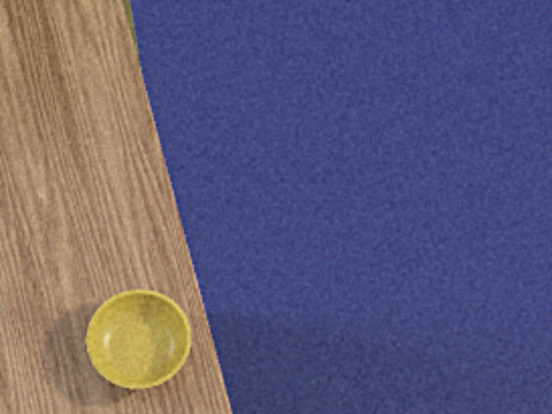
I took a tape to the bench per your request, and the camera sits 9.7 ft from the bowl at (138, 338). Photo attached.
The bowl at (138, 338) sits 9.7 ft from the camera.
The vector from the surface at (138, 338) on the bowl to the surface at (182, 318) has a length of 0.2 ft.
